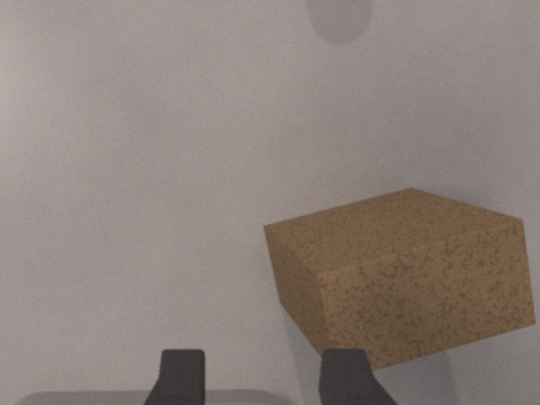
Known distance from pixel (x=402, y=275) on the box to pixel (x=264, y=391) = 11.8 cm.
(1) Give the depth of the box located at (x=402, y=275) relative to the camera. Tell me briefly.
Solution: 20 cm.
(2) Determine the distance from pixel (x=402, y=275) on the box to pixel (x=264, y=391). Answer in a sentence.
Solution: That's given as 11.8 cm.
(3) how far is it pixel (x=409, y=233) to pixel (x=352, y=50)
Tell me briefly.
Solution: Straight line: 9.6 cm.
